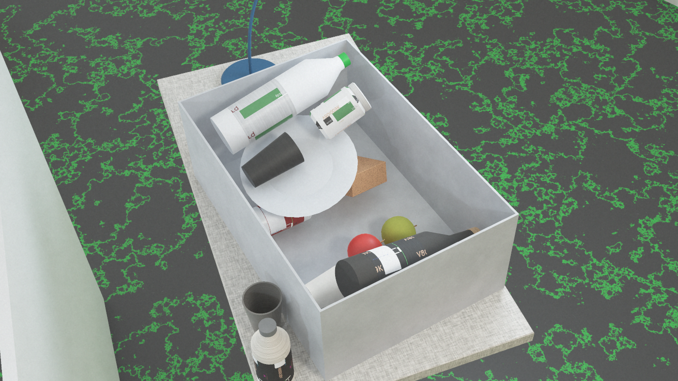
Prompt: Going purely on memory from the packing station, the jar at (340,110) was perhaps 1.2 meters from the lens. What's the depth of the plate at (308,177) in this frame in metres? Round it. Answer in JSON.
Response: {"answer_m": 1.7}

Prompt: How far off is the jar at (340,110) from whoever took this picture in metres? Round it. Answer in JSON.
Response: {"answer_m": 1.6}

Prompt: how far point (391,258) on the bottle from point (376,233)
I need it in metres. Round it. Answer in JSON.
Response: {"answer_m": 0.3}

